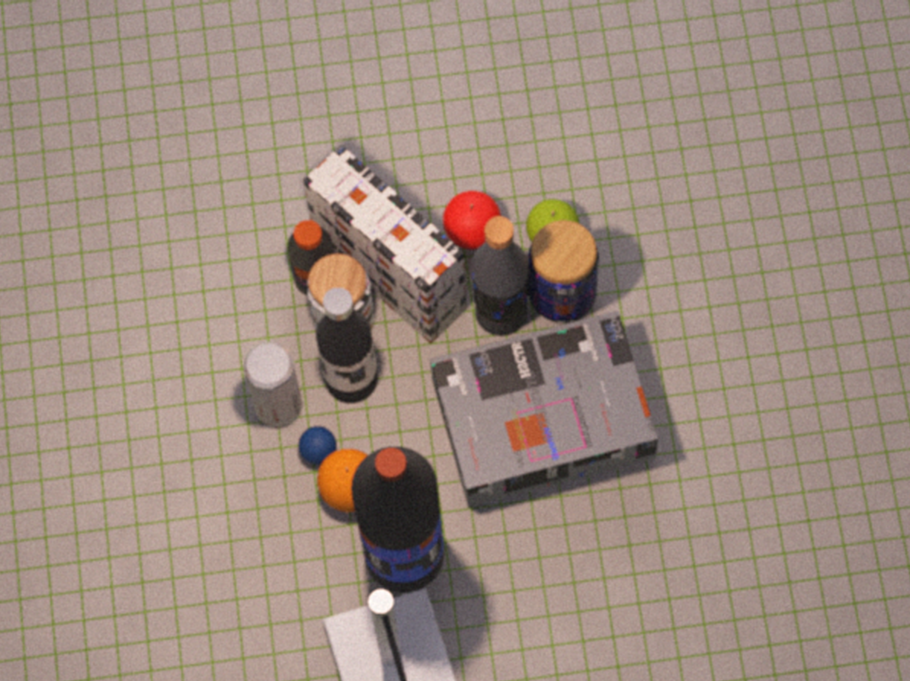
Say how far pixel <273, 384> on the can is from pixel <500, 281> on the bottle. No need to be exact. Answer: 0.3 m
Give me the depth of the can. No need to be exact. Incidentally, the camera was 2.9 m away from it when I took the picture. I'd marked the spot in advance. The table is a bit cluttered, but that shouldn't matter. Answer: 2.9 m
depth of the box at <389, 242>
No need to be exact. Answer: 2.9 m
